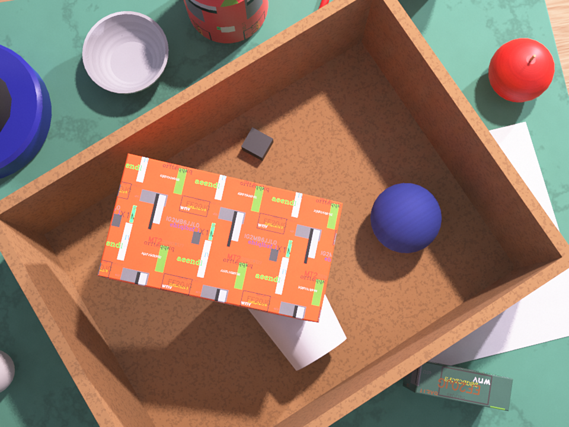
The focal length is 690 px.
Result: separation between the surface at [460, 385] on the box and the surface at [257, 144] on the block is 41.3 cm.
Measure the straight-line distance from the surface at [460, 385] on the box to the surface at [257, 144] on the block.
41.3 cm
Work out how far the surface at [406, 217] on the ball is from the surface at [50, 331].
44.7 cm
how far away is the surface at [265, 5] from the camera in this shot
97.5 cm
